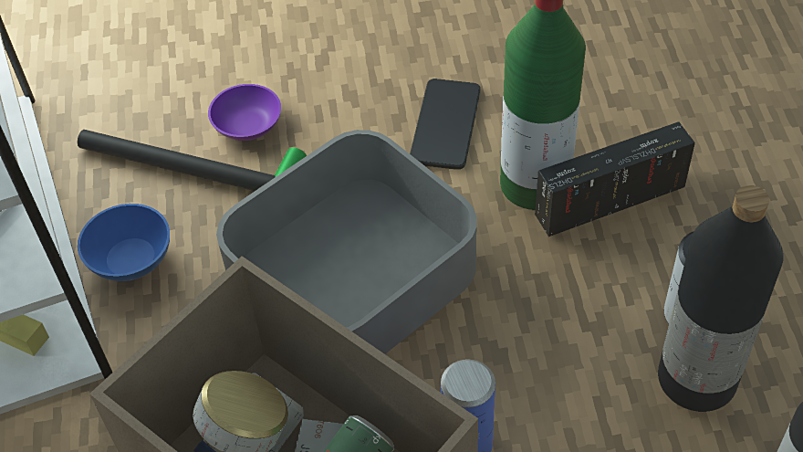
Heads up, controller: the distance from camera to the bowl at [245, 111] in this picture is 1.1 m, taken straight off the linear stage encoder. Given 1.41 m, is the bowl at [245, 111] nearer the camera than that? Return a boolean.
True
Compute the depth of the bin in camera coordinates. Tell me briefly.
Measured from the camera, the bin is 1.01 m away.
